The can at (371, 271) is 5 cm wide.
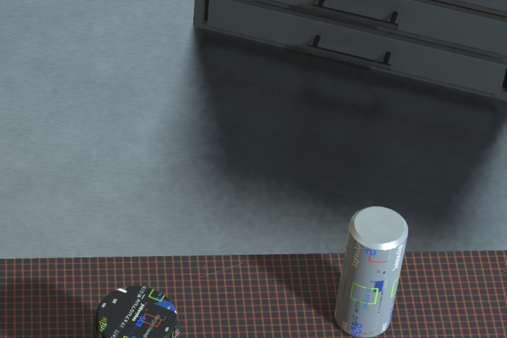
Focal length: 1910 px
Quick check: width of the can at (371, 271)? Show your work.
Real size = 5.0 cm, as given
No estimate is needed, so the answer is 5.0 cm.
